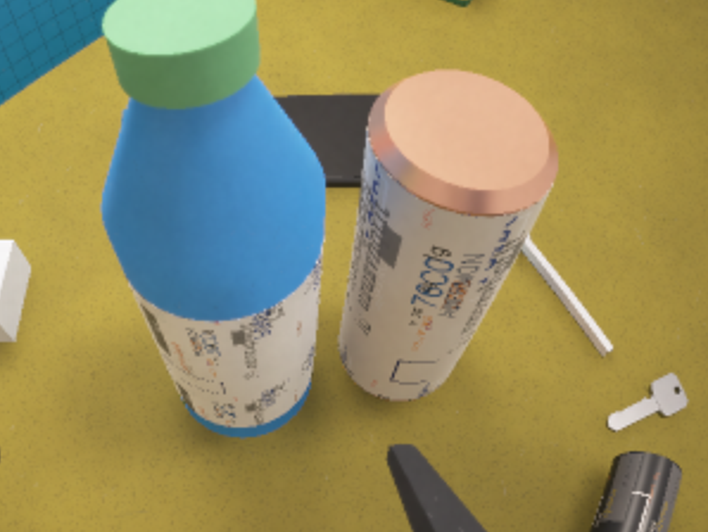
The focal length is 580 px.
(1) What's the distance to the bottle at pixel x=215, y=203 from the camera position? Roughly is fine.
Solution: 5 inches, roughly.
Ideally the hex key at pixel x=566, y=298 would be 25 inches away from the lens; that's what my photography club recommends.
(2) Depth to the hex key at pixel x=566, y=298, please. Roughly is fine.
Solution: It's about 11 inches away.
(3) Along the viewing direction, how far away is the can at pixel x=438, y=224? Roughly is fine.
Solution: Around 6 inches.
